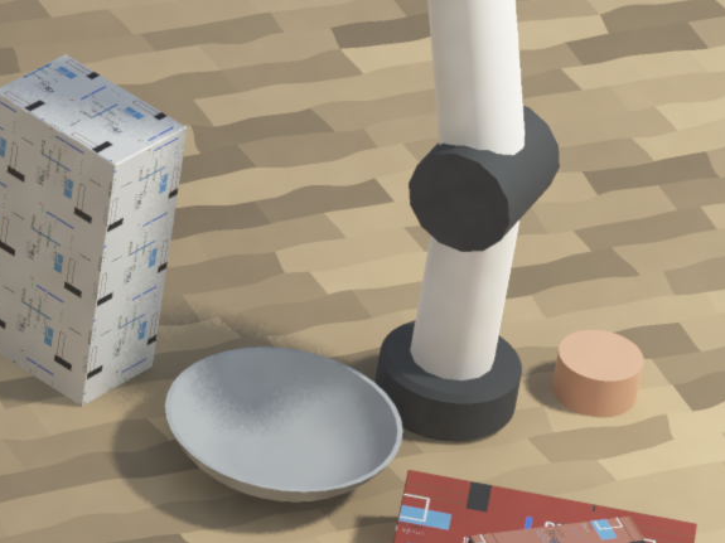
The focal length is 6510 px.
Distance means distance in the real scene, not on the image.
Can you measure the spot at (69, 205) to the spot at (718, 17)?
About 0.66 m.
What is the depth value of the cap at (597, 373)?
About 3.89 m.
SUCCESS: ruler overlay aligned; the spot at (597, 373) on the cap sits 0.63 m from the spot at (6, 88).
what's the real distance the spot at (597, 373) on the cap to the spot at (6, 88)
0.63 m.
